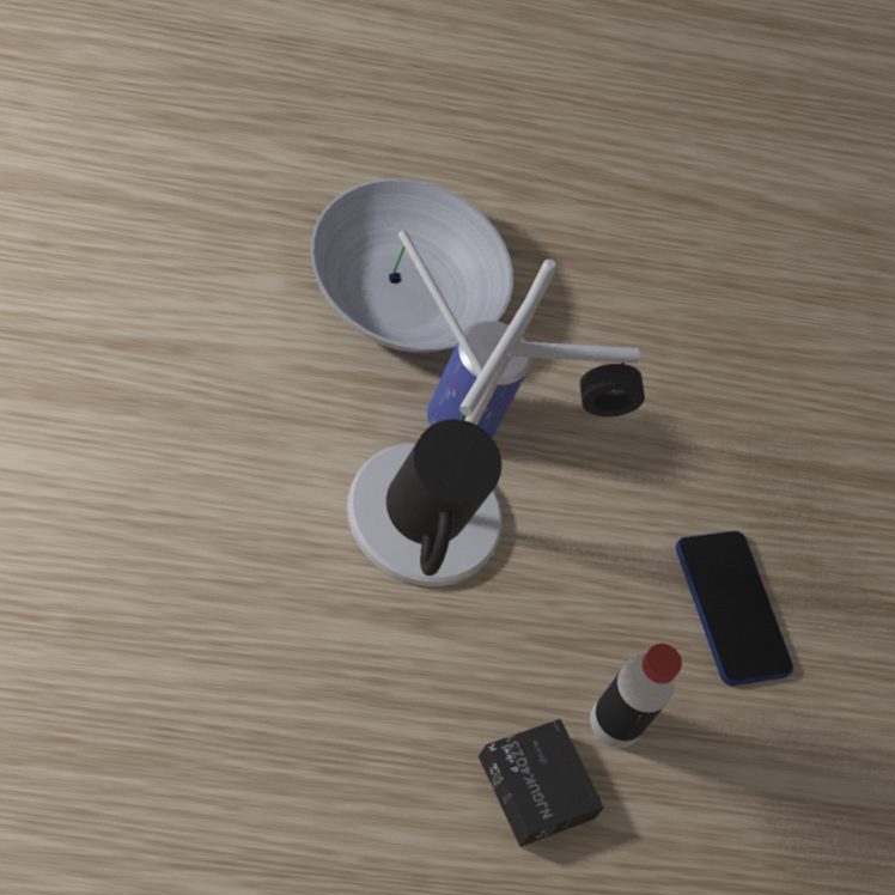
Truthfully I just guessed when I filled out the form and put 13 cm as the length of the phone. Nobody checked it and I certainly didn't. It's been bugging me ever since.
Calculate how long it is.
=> It comes to about 14 cm.
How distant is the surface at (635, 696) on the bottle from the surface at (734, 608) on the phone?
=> approx 20 cm
